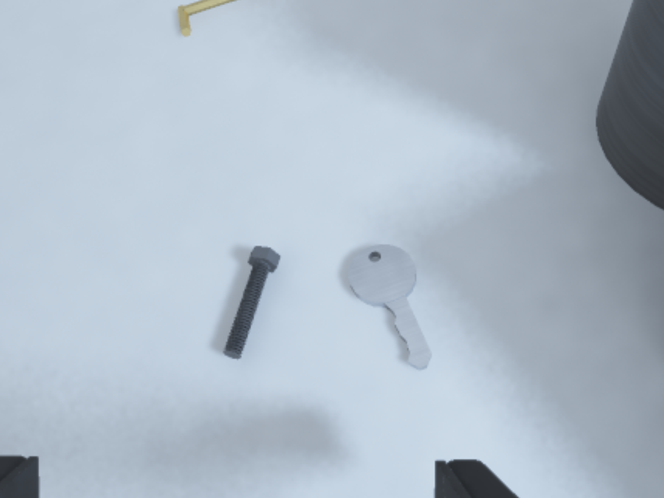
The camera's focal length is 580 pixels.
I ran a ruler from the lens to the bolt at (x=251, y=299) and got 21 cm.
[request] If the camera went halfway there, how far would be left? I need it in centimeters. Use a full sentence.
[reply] It works out to 10.5 cm.
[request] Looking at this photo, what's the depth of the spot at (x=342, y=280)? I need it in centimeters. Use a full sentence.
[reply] The spot at (x=342, y=280) has a depth from the camera of 21.8 cm.
